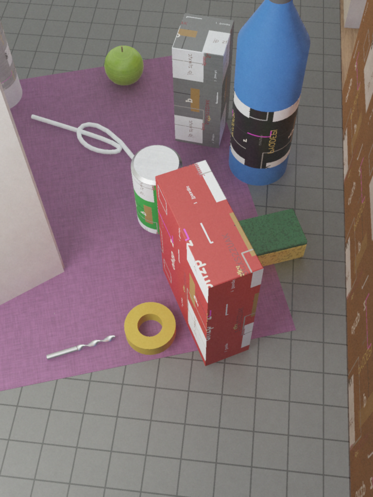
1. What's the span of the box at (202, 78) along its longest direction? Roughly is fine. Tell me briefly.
Somewhere around 19 centimetres.
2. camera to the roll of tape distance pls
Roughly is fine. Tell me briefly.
Around 82 centimetres.
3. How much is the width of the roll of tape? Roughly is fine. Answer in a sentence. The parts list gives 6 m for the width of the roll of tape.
I think there's been a mix-up: it looks like 6 centimetres, not 6 m.
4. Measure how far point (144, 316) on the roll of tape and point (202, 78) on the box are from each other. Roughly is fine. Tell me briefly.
~33 centimetres
